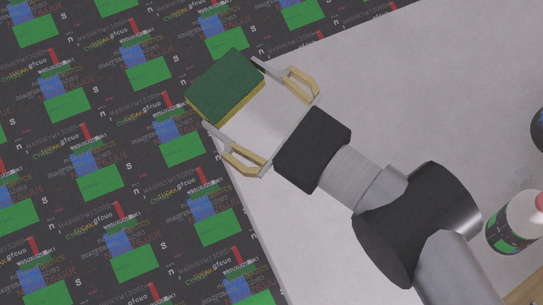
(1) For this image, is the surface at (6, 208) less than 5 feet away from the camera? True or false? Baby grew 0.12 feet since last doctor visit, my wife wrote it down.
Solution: False.
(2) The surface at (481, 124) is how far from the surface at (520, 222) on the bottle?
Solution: ~0.8 feet.
